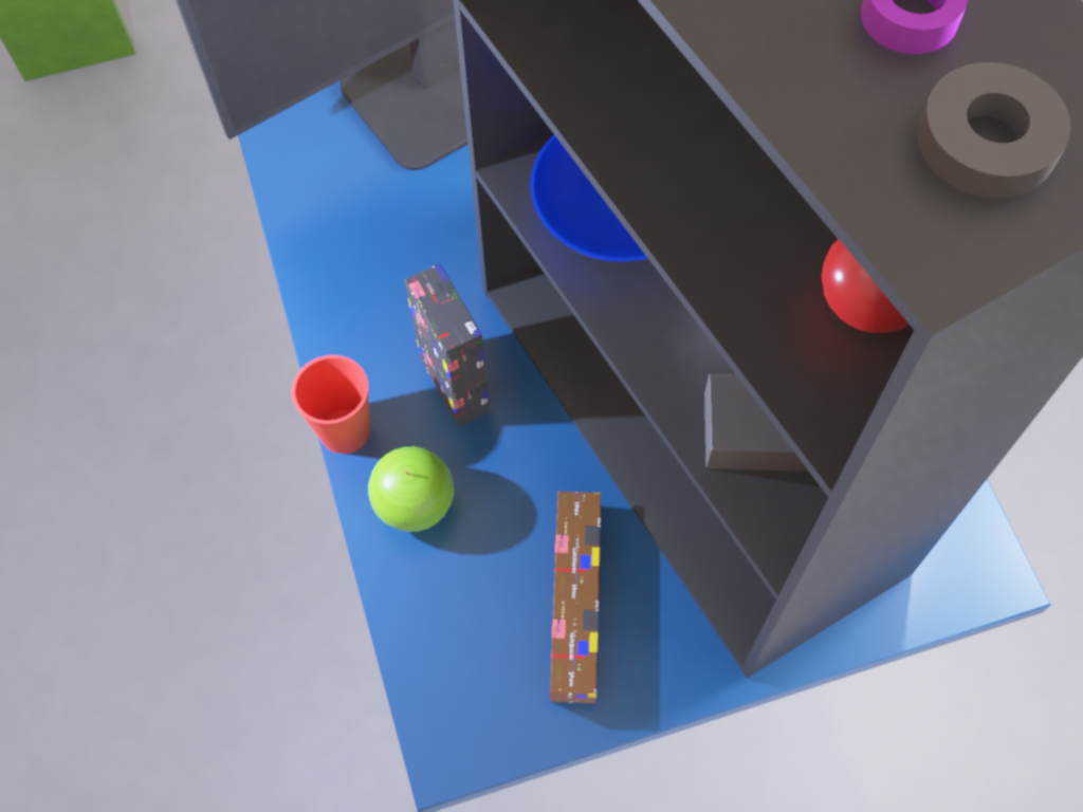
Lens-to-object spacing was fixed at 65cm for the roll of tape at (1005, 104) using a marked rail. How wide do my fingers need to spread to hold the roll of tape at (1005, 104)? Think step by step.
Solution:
Distance from the camera = 65.0 cm (as stated)
Opposite edges: (928, 97), (1056, 161)
Span in pixels = sqrt((1056 - 928)^2 + (161 - 97)^2) = 143 px
Focal length: about 1290 px
Real span = distance from the camera * span in pixels / focal length = 65.0 * 143 / 1290 = 7.2 cm
